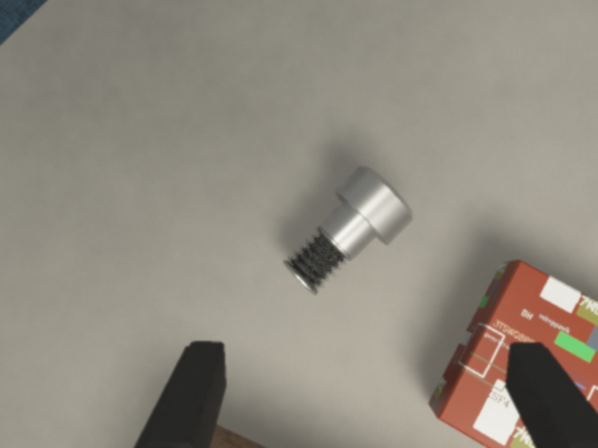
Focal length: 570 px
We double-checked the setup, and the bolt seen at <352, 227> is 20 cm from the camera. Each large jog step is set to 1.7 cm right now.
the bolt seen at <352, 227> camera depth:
20 cm
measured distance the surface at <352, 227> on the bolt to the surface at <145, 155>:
9 cm
